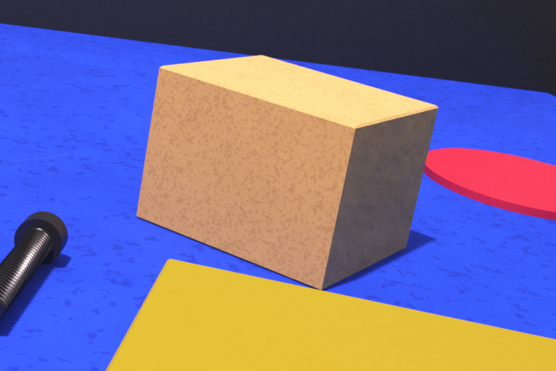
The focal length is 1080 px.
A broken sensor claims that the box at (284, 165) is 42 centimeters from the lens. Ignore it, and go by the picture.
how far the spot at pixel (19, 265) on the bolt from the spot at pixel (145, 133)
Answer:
21.4 centimeters
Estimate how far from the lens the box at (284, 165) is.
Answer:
36.4 centimeters
